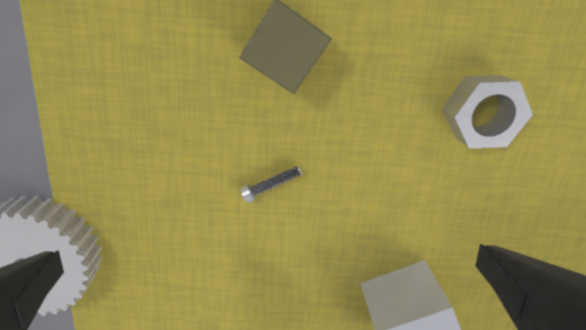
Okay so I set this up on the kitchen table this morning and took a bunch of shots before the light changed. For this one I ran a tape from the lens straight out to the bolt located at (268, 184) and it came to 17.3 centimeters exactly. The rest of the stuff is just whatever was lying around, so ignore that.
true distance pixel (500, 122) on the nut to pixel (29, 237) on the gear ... 19.6 centimeters
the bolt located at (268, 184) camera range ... 17.3 centimeters
